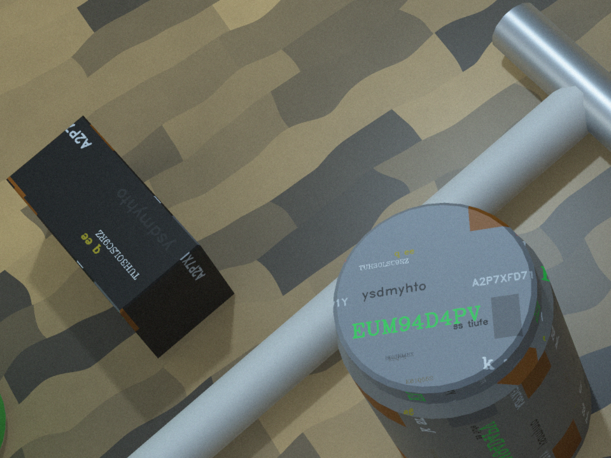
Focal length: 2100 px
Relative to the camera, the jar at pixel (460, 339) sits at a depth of 80.4cm.
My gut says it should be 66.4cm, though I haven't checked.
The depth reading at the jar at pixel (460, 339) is 80.4cm.
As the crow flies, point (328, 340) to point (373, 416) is 4cm.
